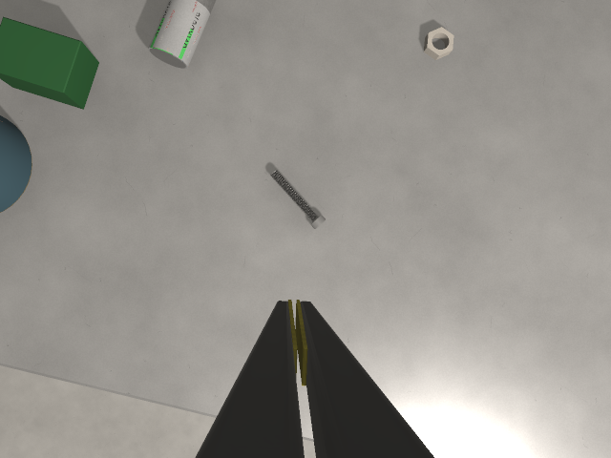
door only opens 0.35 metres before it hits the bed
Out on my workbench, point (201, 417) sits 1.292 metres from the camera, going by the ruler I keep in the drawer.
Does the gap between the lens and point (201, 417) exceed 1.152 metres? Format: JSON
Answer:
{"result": true}
